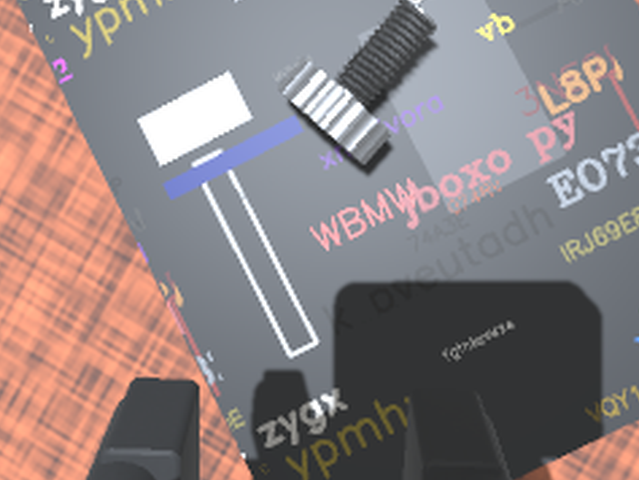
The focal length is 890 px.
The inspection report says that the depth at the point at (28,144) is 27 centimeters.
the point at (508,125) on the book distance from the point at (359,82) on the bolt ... 4 centimeters.
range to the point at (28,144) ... 27 centimeters.
